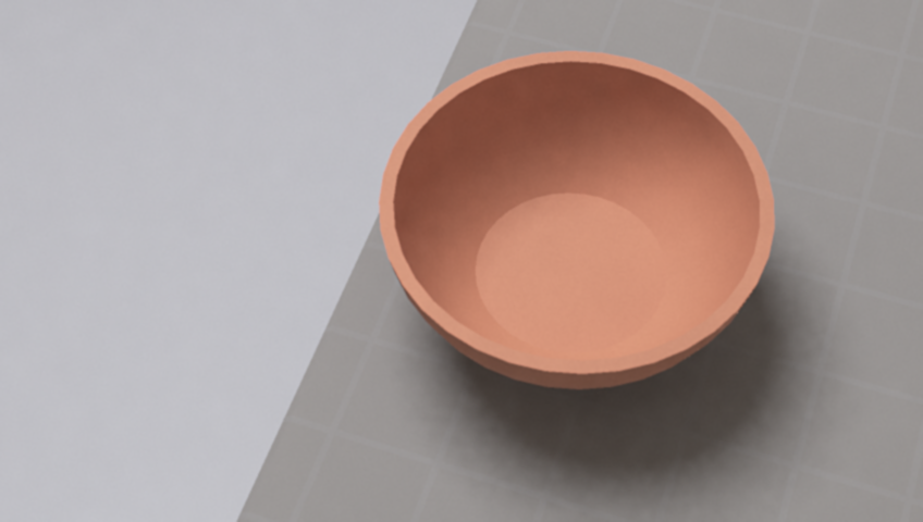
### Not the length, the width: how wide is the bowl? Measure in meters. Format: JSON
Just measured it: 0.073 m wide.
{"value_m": 0.073}

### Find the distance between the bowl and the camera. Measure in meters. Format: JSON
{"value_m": 0.322}

